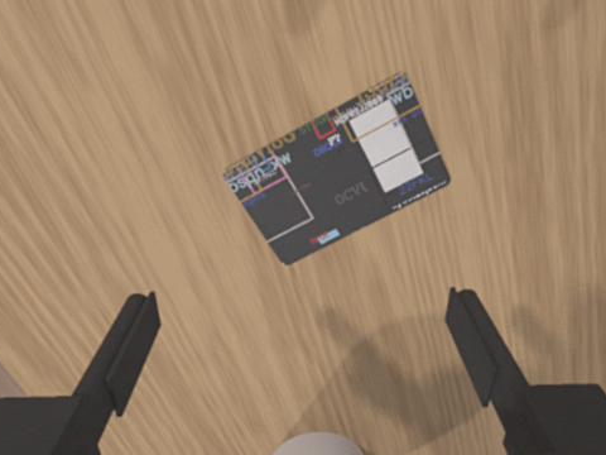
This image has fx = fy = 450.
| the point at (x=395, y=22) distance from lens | 16.9 centimeters. |
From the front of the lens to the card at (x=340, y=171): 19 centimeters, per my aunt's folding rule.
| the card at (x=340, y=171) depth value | 19 centimeters. |
